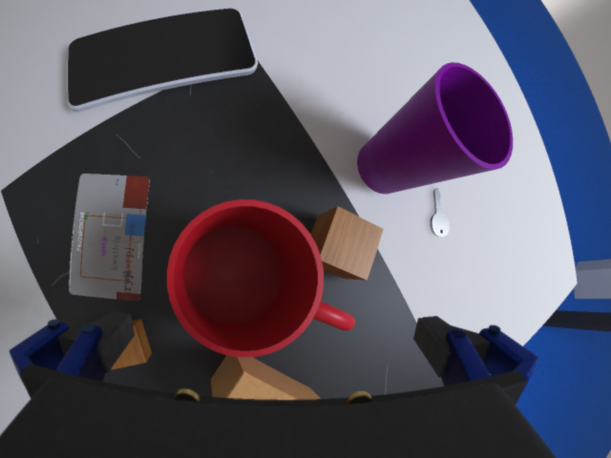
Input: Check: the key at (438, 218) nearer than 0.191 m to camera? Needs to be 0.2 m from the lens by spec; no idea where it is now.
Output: Nope.
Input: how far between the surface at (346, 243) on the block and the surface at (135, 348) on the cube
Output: 0.147 m.
